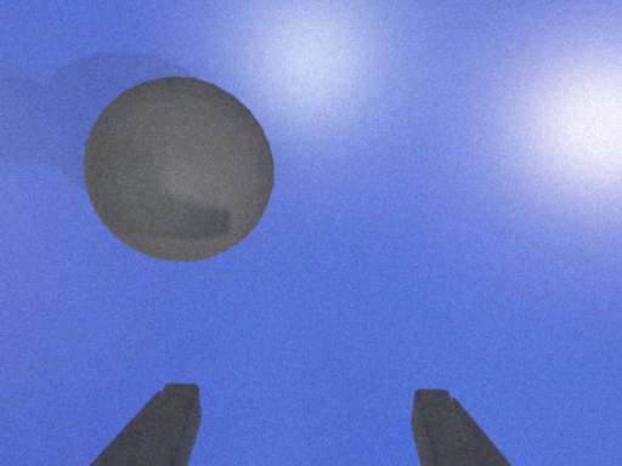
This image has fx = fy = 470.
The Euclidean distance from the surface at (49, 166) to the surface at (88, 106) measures 3.5cm.
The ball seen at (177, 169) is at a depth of 14cm.
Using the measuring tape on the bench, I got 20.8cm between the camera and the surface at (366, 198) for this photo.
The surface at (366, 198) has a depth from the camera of 20.8cm.
